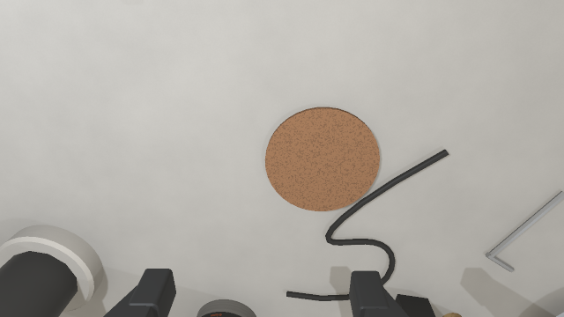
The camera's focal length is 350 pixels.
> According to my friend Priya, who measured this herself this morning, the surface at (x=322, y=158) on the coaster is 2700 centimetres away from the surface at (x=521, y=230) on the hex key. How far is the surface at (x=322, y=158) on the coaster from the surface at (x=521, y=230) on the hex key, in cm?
That 2700 centimetres doesn't fit this picture. I'd estimate 17.9 centimetres.
